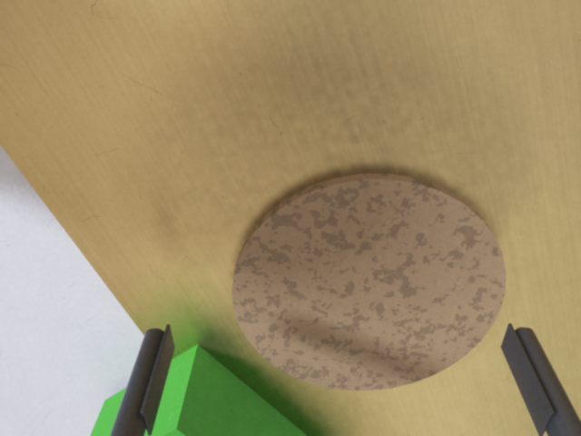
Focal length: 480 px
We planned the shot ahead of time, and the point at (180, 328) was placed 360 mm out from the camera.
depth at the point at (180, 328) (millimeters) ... 360
